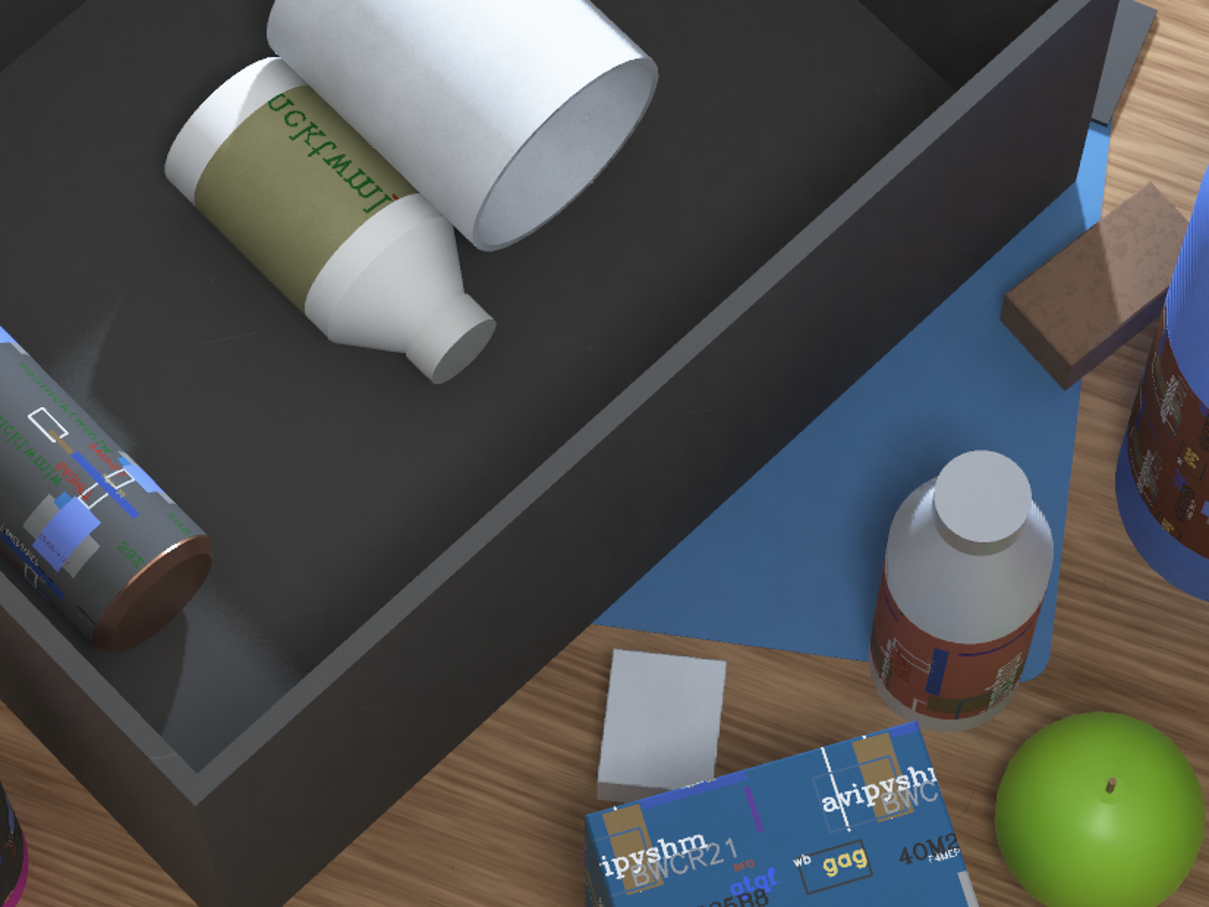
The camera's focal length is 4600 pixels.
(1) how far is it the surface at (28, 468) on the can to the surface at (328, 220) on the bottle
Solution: Around 0.13 m
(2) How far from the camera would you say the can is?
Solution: Around 1.52 m
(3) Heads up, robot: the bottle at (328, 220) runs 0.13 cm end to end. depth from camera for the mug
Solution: Around 1.52 m
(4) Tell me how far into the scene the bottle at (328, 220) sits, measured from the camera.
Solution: Around 1.55 m
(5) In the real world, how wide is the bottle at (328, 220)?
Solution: Around 0.06 m
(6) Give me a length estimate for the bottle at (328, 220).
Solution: That 0.13 cm doesn't fit this picture. I'd estimate 0.13 m.
